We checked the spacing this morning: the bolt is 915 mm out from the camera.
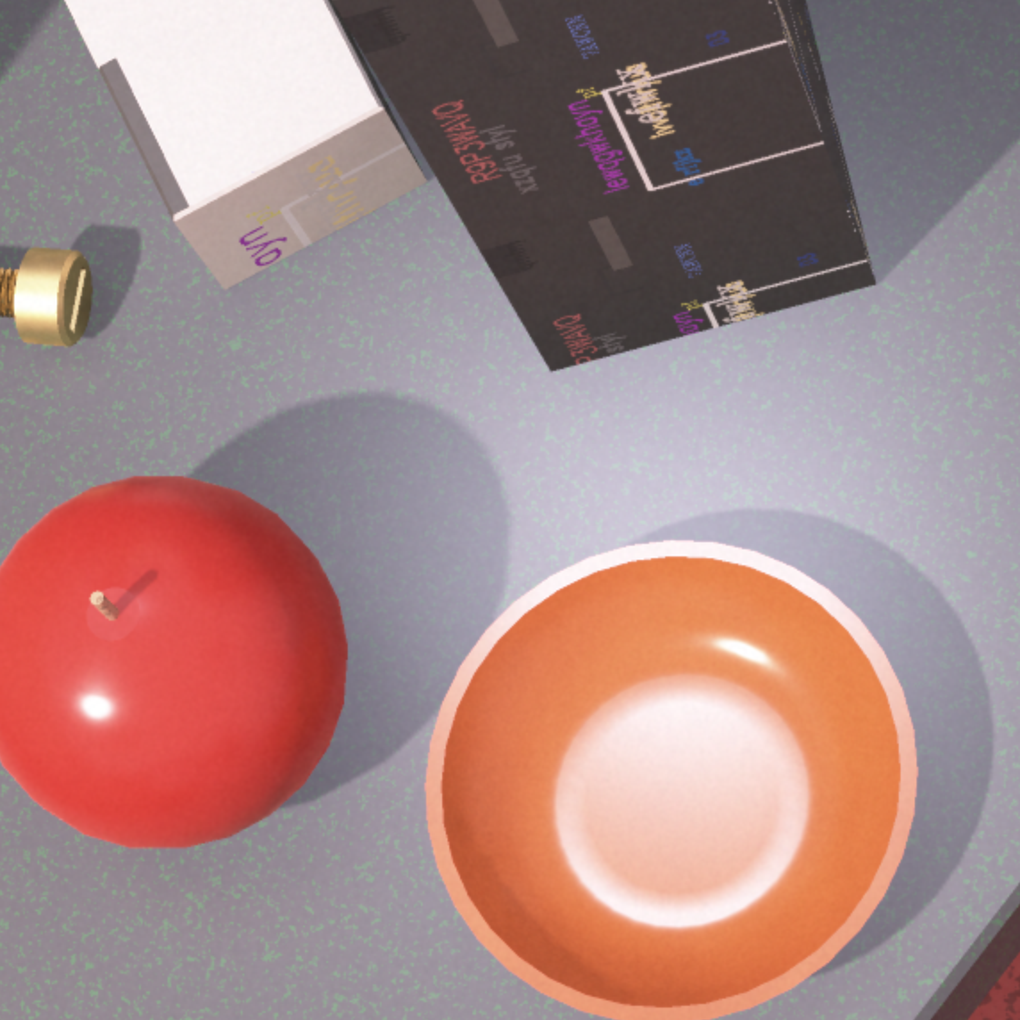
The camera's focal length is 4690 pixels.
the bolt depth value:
915 mm
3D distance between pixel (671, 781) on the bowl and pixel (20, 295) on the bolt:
161 mm
